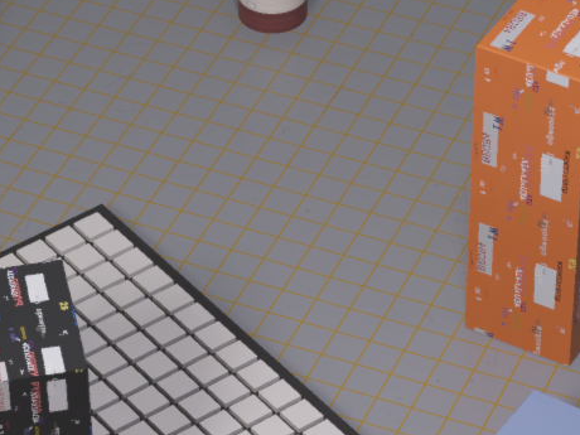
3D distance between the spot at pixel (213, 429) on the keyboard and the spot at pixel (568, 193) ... 0.7 feet.
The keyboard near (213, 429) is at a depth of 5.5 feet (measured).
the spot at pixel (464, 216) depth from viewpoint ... 6 feet.
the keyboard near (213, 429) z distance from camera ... 5.5 feet.
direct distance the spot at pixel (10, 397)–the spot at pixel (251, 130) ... 1.6 feet.
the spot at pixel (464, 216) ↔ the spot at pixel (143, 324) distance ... 0.7 feet.
